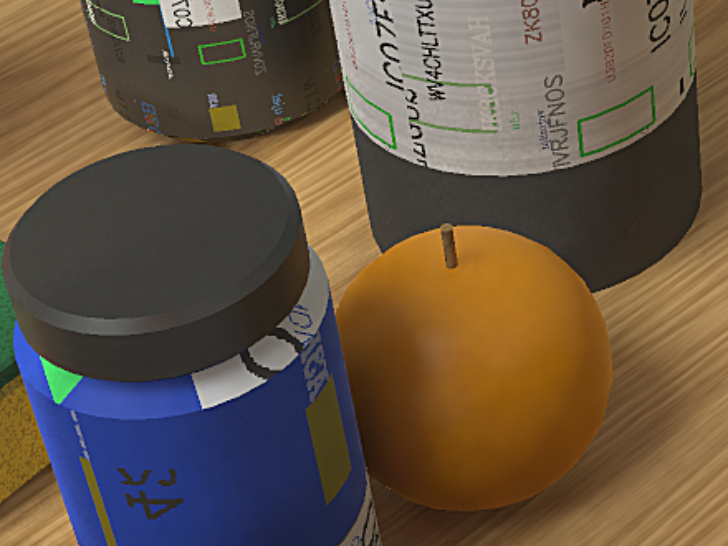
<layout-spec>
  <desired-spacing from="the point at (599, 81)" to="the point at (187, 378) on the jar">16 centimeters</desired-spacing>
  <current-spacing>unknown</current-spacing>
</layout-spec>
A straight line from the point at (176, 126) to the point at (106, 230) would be 19.5 centimeters long.
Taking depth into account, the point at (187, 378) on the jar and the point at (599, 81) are 14.6 centimeters apart.
